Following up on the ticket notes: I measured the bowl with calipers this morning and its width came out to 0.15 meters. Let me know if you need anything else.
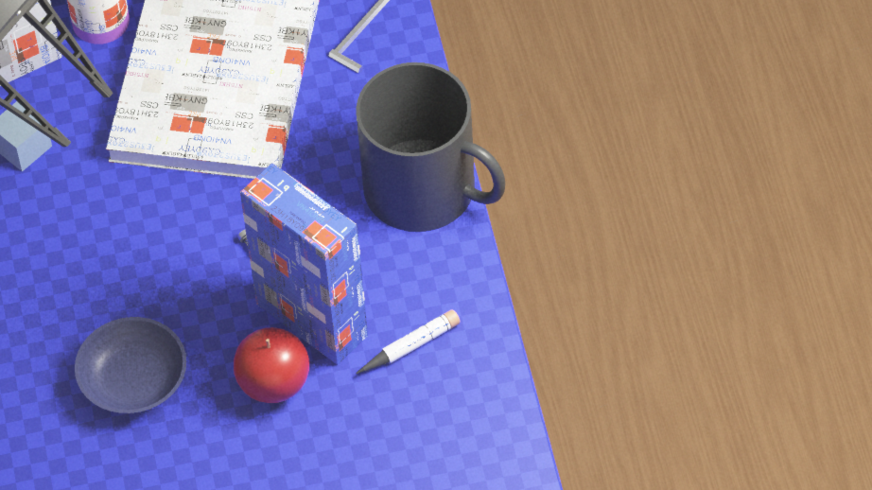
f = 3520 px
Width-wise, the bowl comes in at 0.15 meters.
